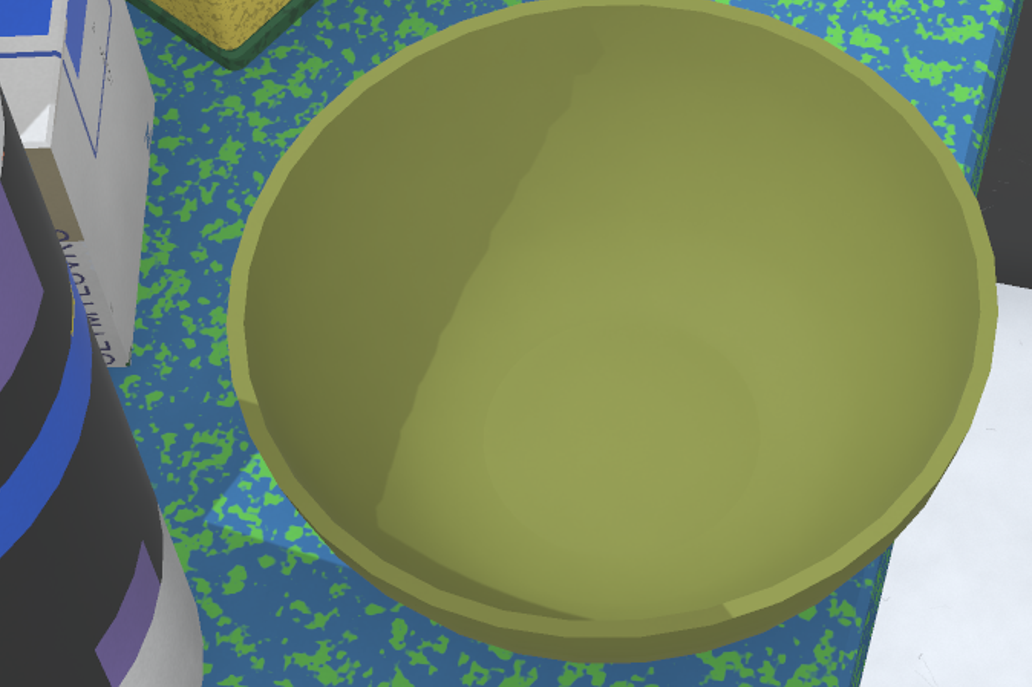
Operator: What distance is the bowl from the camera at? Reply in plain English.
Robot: Estimated at 52.2 centimetres.
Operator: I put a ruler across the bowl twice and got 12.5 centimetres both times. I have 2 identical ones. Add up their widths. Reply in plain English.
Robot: That comes to 25 centimetres.
